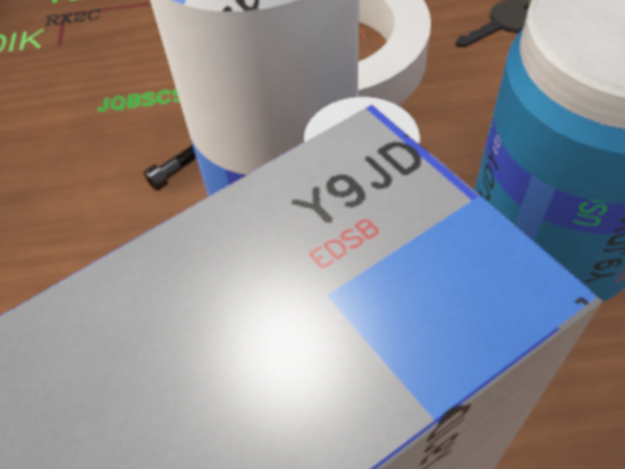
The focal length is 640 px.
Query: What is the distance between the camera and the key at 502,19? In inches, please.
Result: 15.2 in
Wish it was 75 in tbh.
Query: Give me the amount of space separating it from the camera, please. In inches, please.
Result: 15.2 in
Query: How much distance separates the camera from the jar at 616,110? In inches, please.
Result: 7.4 in
